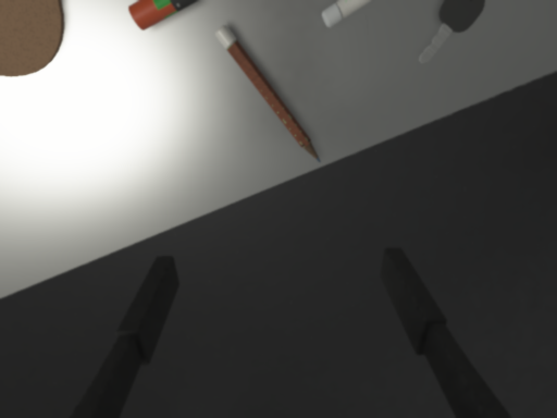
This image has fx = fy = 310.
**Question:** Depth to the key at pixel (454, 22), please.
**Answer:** 0.204 m.

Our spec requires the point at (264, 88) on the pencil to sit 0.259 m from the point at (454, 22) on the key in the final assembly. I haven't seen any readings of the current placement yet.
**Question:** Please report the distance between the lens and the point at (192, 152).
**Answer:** 0.245 m.

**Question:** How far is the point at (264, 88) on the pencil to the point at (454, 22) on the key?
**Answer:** 0.13 m.

